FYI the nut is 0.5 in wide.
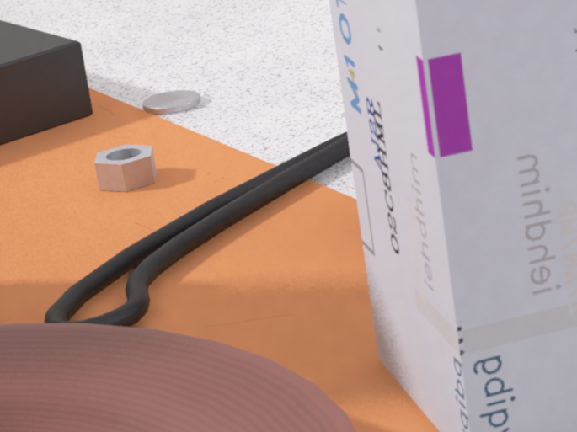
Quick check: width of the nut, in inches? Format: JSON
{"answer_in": 0.5}
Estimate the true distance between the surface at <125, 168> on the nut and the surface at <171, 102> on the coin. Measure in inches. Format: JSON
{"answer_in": 2.3}
